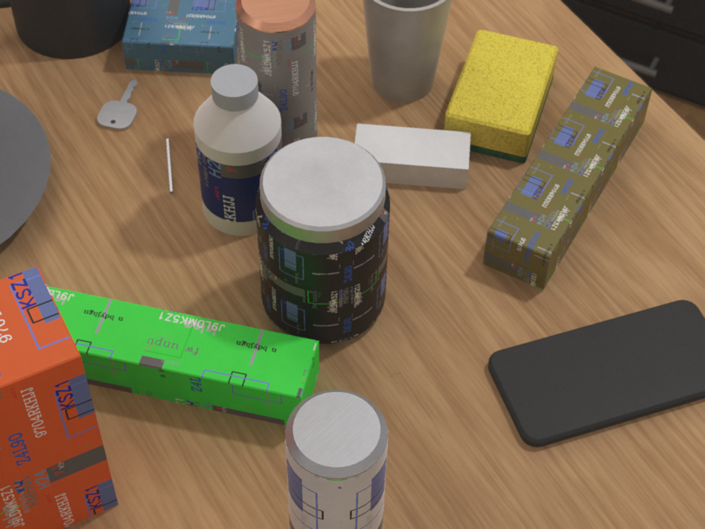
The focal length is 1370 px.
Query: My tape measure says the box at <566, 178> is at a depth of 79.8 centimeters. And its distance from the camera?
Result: 79.8 centimeters
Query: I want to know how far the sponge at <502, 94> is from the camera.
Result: 84.4 centimeters
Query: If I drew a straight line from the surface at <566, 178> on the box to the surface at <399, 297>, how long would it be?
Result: 12.1 centimeters
